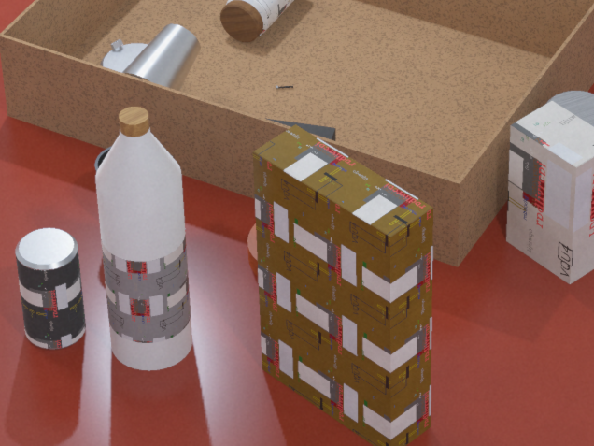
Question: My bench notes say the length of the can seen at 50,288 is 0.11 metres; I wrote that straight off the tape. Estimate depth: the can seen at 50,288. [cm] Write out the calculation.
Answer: True span = 11.0 cm (as stated)
Edges: (44, 228), (58, 348)
Apparent span = √((58 − 44)² + (348 − 228)²) = 121 px
Focal length ≈ 2570 px
Depth = focal length × true span ÷ apparent span = 2570 × 11.0 ÷ 121 = 233.6 cm
